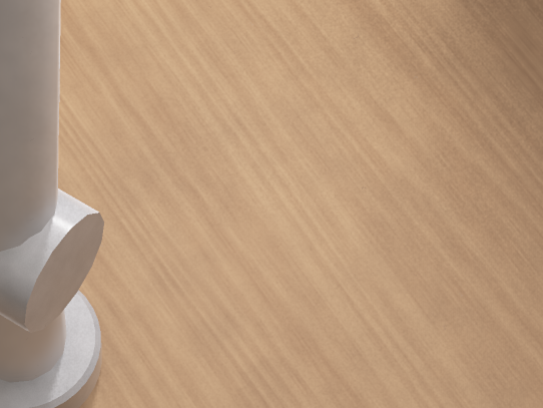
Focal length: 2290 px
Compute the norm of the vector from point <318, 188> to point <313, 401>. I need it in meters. Approx. 0.18 meters
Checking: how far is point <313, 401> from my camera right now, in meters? Approx. 1.72 meters
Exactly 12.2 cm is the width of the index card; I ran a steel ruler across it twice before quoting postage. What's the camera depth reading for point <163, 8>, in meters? Approx. 1.89 meters
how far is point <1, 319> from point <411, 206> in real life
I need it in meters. Approx. 0.37 meters
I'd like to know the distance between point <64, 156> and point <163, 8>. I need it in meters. Approx. 0.16 meters
